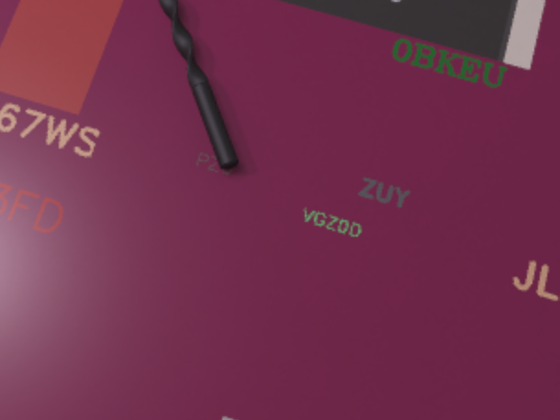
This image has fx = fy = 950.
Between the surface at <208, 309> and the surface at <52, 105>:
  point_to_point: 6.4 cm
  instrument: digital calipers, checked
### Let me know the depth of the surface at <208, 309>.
22 cm

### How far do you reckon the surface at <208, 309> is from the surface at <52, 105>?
6.4 cm

